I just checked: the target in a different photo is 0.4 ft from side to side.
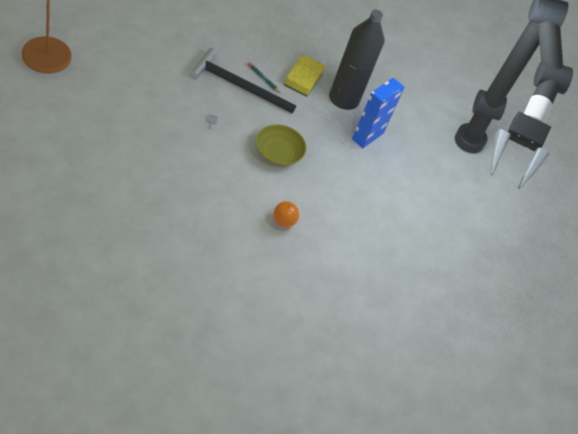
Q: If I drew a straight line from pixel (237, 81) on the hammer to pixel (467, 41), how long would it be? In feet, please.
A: 2.5
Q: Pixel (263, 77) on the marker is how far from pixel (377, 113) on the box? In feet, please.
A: 1.2
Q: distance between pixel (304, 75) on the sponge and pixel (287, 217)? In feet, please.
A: 1.6
